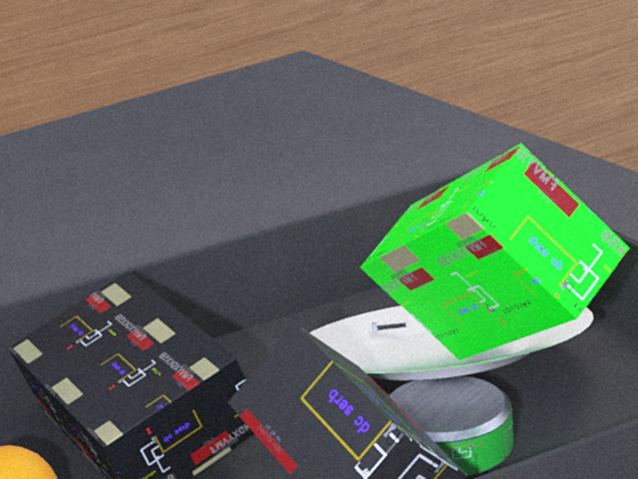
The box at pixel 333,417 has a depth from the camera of 42 inches.
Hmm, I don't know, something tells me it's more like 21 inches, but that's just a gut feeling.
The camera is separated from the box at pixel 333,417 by 42 inches.
